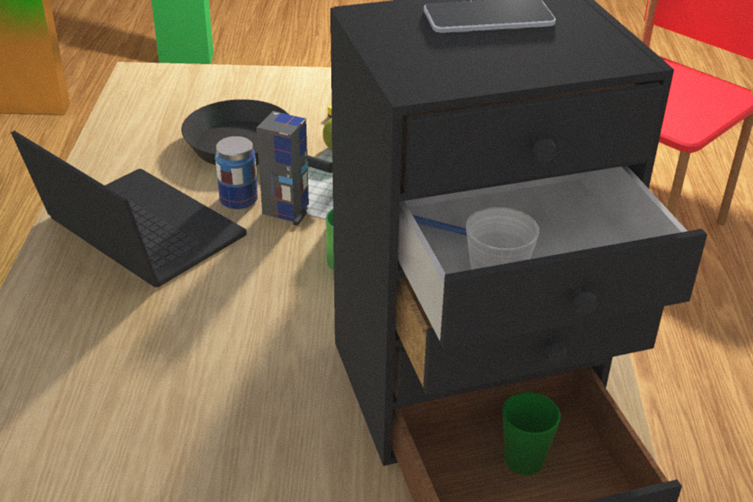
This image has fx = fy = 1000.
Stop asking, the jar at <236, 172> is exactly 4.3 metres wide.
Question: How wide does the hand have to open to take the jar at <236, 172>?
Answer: It looks closer to 0.07 metres, so I'd double-check that 4.3 metres.

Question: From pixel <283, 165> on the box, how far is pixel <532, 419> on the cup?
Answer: Roughly 0.71 metres.

